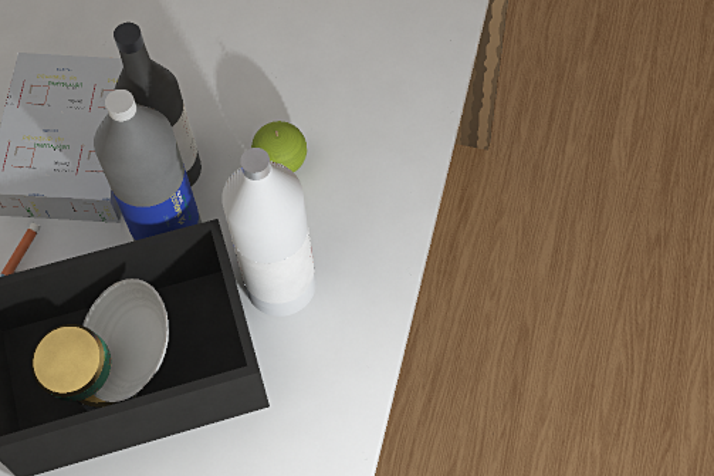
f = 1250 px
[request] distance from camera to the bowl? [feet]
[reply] It's about 4.8 ft away.
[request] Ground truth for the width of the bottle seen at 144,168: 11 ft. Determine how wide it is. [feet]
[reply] 11 ft can't be right. It looks like about 0.3 ft.
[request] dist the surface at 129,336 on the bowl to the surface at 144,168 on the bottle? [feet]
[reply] ~0.7 ft
